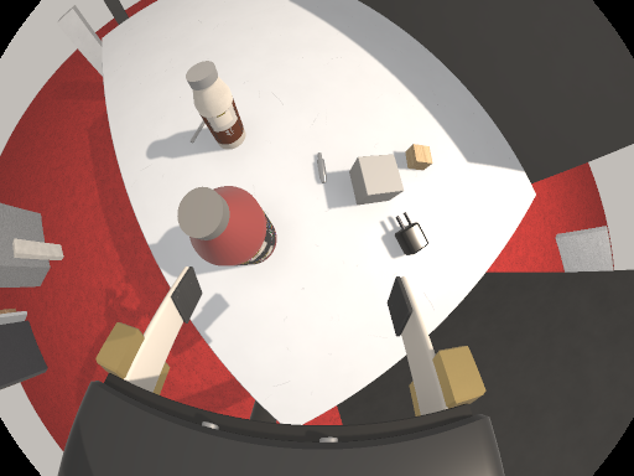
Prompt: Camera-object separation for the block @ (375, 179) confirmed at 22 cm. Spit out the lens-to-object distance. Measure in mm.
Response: 220 millimetres from the camera.

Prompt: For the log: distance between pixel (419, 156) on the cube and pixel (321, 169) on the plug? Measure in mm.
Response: I get 123 millimetres.

